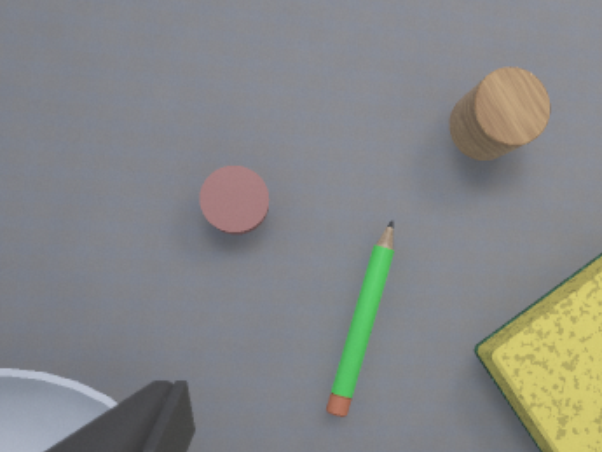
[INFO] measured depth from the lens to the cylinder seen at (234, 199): 36.2 centimetres
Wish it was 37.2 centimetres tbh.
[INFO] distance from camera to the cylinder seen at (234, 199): 36.2 centimetres
